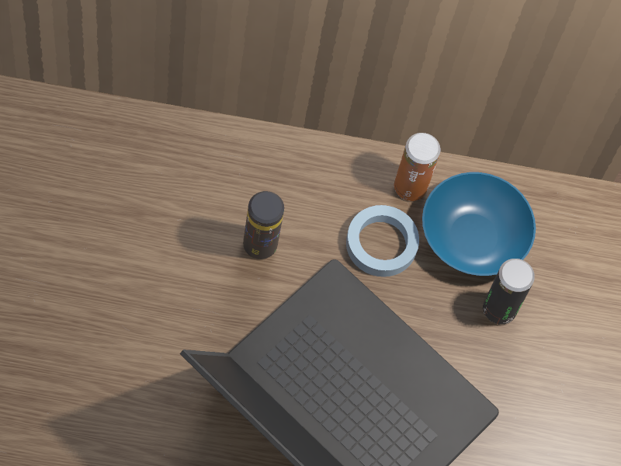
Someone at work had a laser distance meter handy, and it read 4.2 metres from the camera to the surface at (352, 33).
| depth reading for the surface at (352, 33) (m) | 4.2 |
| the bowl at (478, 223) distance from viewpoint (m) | 3.7 |
